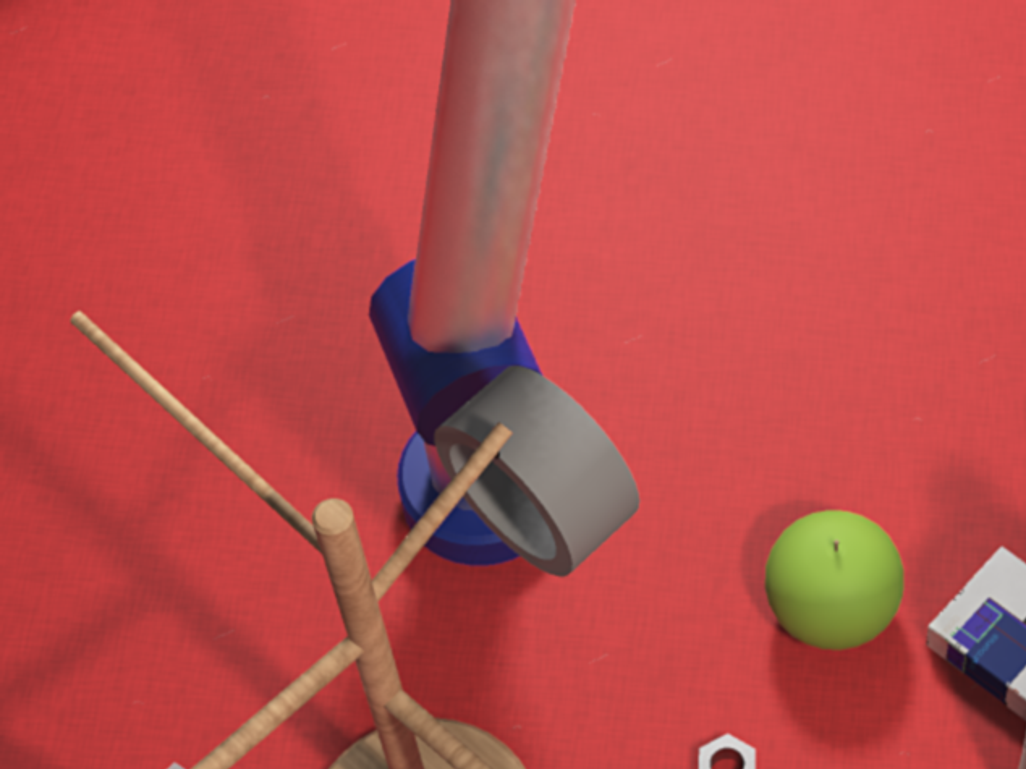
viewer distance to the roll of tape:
123 cm
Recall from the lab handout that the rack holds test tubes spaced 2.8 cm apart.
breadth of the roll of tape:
10 cm
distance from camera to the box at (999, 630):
149 cm
